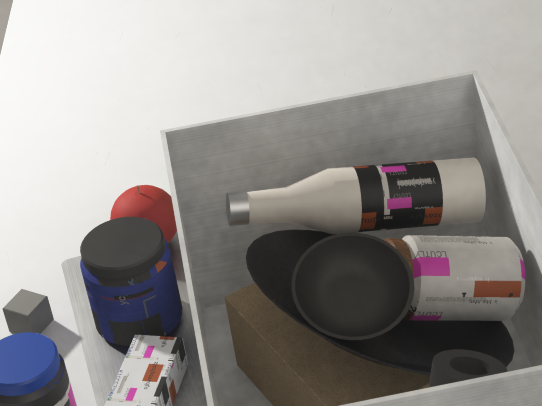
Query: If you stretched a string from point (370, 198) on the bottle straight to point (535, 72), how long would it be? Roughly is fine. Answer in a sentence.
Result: Measured point to point, point (370, 198) on the bottle and point (535, 72) are 0.5 m apart.
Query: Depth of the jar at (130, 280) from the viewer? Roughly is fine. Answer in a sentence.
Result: The distance between the lens and the jar at (130, 280) is 1.4 m.
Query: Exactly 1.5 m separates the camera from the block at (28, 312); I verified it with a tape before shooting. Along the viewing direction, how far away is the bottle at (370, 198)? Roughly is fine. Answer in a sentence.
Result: Measured from the camera, the bottle at (370, 198) is 1.3 m away.
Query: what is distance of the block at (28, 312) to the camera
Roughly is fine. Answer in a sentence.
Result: The range from the camera to the block at (28, 312) is 1.5 m.
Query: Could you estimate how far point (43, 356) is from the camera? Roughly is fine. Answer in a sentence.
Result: Along the camera's viewing axis, point (43, 356) is 1.3 m out.
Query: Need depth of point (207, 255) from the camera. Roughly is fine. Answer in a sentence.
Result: The depth of point (207, 255) is 1.5 m.
